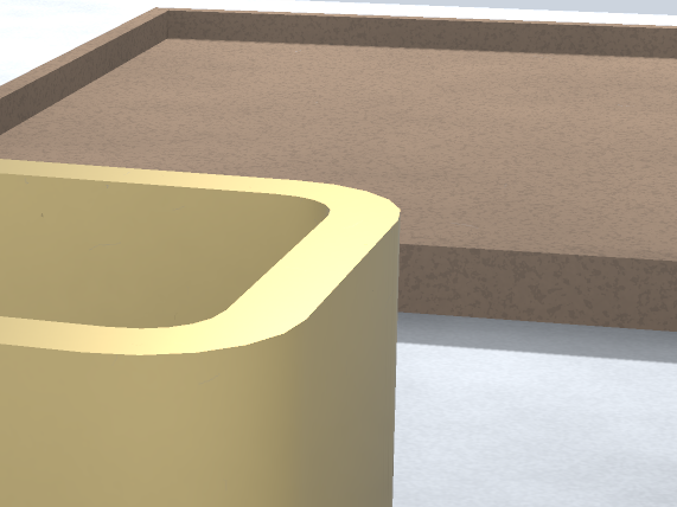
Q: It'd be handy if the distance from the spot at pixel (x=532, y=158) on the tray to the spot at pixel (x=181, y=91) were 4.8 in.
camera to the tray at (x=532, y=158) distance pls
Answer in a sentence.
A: In camera coordinates, the tray at (x=532, y=158) has a depth of 16.2 in.
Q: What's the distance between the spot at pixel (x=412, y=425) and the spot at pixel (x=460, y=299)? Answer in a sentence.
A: A string stretched from the spot at pixel (x=412, y=425) to the spot at pixel (x=460, y=299) would measure 1.8 in.
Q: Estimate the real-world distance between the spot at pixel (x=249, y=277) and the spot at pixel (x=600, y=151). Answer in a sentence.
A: The segment joining the spot at pixel (x=249, y=277) and the spot at pixel (x=600, y=151) has a length of 8.6 in.
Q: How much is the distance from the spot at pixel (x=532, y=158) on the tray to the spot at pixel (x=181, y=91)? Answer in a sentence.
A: Measured point to point, the spot at pixel (x=532, y=158) on the tray and the spot at pixel (x=181, y=91) are 4.1 in apart.
